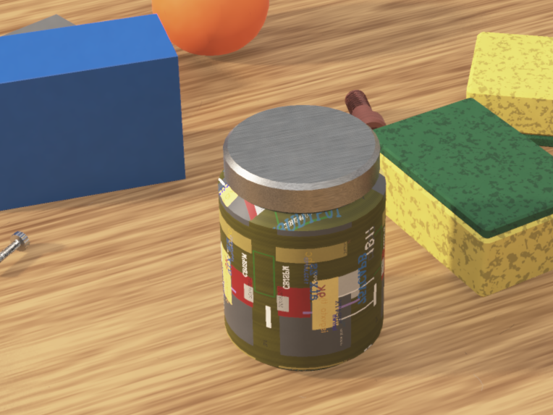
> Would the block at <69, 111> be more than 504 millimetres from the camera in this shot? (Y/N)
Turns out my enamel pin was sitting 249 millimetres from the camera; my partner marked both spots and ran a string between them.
Y
